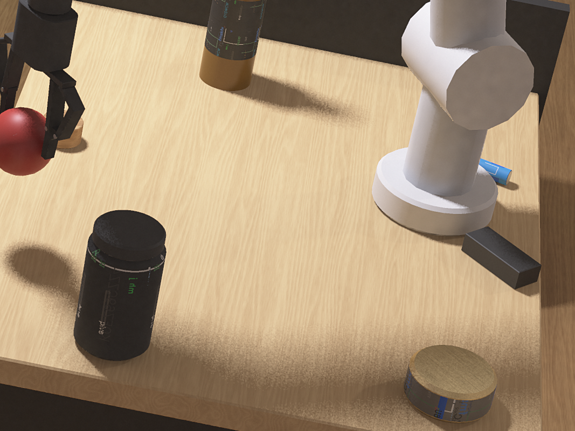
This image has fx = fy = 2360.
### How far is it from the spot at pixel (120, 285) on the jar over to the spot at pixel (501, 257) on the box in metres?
0.47

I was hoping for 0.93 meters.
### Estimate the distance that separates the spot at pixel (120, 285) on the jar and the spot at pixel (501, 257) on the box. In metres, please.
0.47

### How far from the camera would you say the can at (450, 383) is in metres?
2.2

